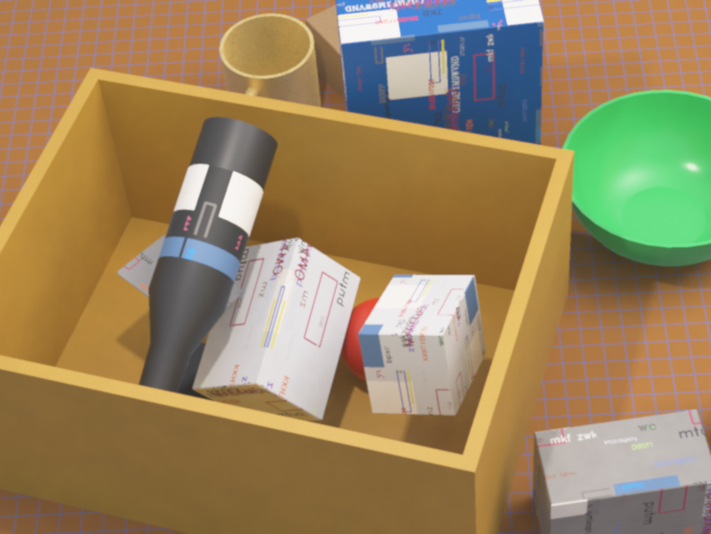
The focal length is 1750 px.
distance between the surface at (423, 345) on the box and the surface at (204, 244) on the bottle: 0.18 m
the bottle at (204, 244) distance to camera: 1.3 m
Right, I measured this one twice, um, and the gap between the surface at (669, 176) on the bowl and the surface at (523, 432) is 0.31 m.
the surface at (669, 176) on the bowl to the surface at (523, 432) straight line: 0.31 m
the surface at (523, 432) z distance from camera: 1.36 m
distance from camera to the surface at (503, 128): 1.44 m
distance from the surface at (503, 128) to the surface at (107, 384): 0.41 m
